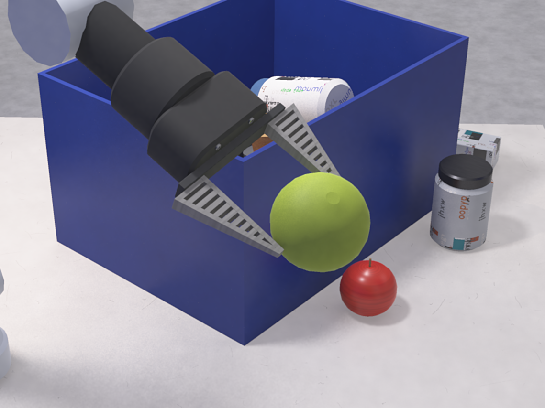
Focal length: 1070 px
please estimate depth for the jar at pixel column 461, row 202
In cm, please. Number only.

122.3

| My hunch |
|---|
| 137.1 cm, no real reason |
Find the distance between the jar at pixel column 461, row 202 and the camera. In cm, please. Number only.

122.3

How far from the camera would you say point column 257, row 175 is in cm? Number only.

102

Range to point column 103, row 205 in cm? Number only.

117.8

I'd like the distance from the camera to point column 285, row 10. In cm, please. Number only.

142.2

